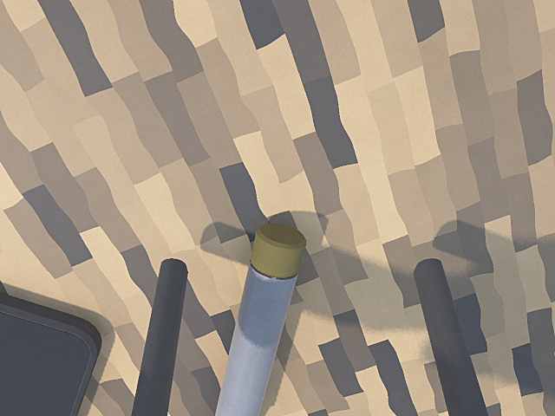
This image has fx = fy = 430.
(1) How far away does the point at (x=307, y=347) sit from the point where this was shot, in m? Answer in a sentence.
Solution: I'd estimate 0.16 m.
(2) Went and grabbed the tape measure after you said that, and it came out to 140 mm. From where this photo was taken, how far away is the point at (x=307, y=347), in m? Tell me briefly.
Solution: 0.14 m, as you mentioned.
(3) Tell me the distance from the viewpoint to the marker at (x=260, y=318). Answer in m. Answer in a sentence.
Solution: The camera is 0.118 m from the marker at (x=260, y=318).
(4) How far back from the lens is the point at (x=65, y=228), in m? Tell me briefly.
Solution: Depth: 0.121 m.
